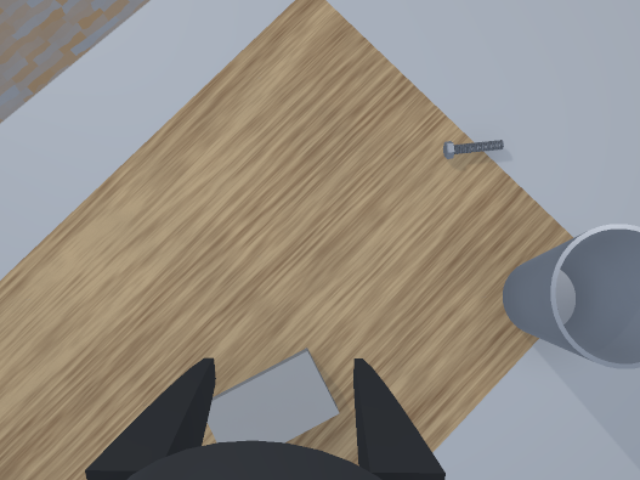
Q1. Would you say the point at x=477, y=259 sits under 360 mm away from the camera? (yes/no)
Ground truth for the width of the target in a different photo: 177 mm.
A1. no

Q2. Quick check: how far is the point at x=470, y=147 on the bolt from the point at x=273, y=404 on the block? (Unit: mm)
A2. Straight line: 251 mm.

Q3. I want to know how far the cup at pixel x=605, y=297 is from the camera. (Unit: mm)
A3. It's 391 mm away.

